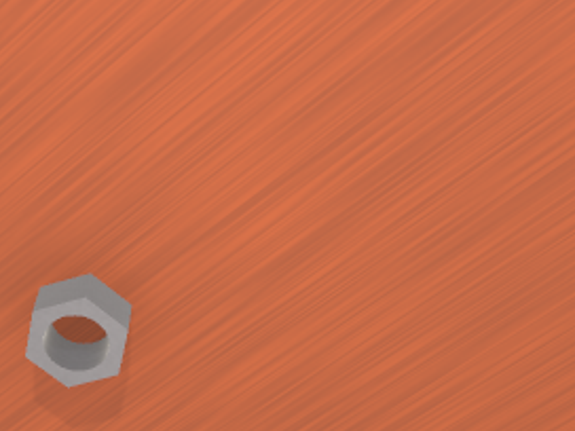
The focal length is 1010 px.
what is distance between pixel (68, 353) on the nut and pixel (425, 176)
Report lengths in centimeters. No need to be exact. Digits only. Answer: 5
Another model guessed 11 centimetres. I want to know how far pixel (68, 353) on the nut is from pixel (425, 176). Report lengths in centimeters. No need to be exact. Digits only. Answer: 5
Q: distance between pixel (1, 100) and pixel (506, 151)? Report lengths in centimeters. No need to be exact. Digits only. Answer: 6
